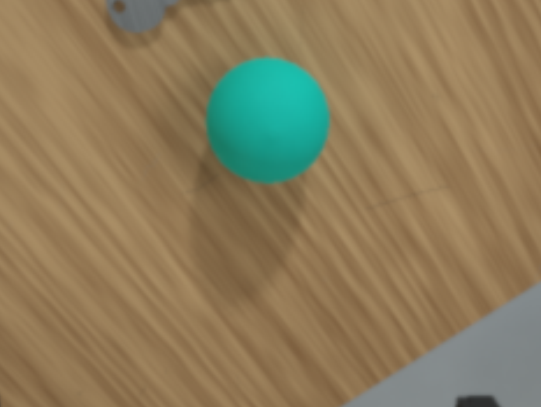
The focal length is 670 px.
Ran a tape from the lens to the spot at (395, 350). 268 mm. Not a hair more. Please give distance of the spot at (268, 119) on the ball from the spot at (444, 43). Roughly 78 mm
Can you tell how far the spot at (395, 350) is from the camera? 268 mm
